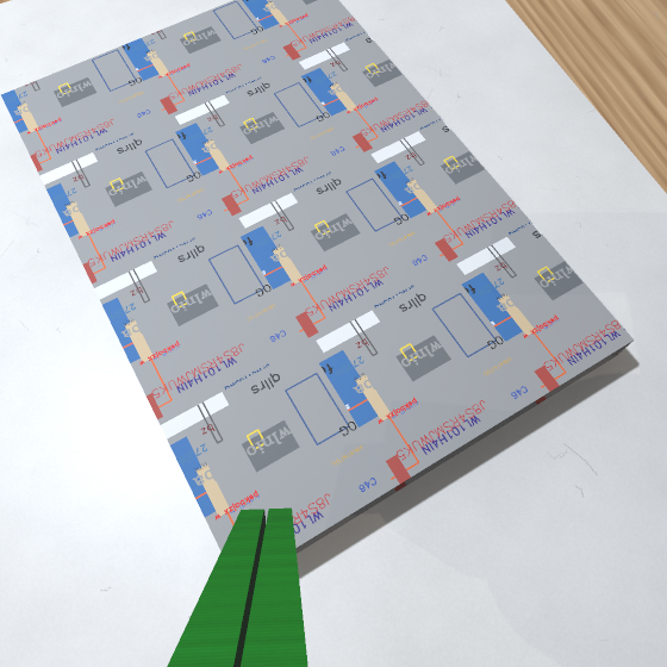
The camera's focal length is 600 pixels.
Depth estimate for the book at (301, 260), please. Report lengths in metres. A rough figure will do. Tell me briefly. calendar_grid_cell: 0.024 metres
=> It's roughly 0.21 metres from the lens.
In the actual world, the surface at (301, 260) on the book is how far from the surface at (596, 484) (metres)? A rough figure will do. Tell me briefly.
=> I get 0.12 metres.
